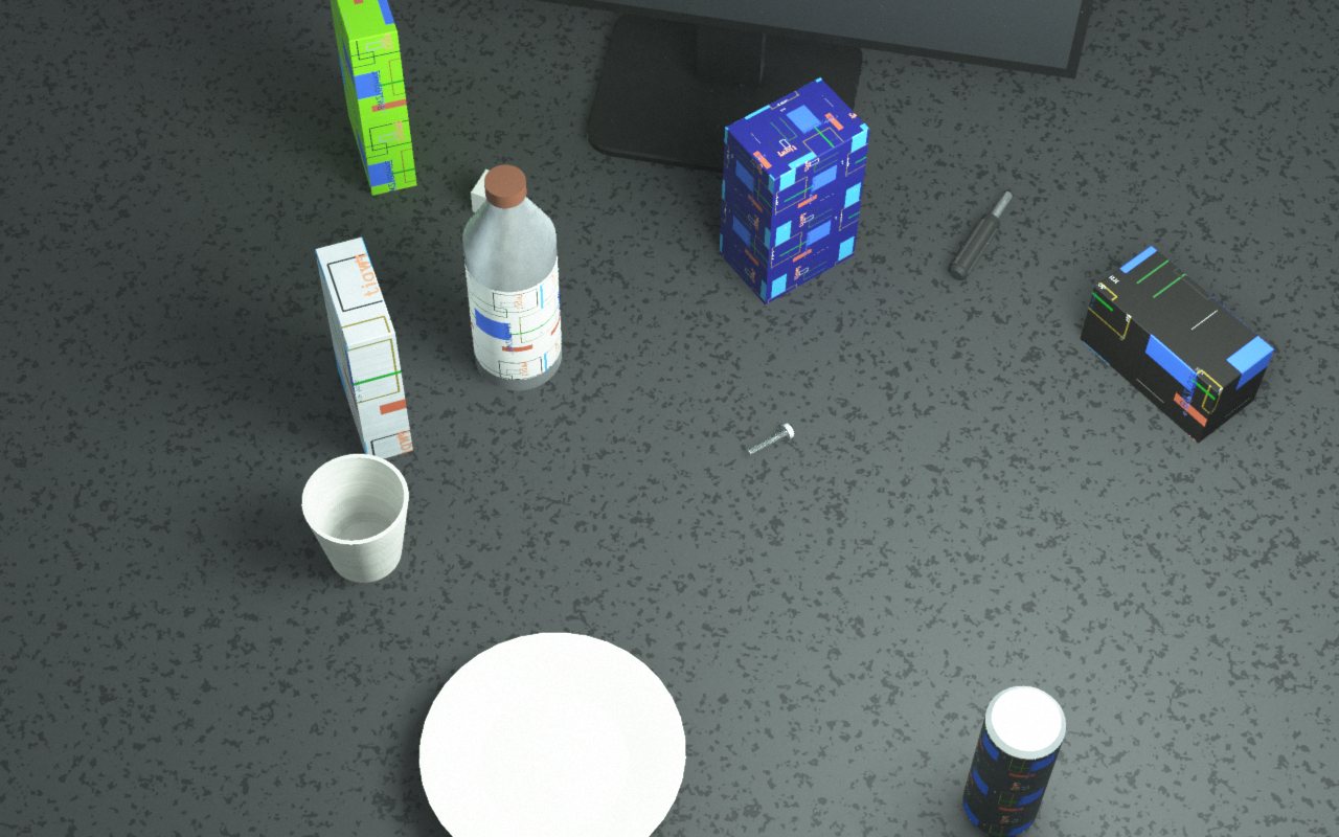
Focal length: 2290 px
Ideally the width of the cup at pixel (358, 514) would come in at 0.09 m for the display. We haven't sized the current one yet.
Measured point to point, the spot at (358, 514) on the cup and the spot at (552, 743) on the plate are 0.24 m apart.
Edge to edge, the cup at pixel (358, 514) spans 0.08 m.
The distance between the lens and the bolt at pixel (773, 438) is 1.77 m.
